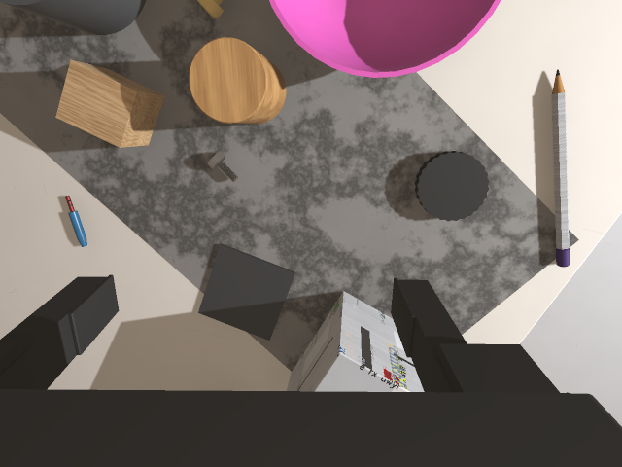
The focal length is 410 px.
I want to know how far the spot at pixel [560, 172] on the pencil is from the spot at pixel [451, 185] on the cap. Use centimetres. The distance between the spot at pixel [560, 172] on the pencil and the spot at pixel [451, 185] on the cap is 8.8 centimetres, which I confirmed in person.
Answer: 8.8 cm
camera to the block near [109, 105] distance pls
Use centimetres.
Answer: 32 cm
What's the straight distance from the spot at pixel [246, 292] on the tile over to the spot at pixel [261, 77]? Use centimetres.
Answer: 20.6 cm
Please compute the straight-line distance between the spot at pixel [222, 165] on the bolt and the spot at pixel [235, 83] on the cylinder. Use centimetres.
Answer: 9.9 cm
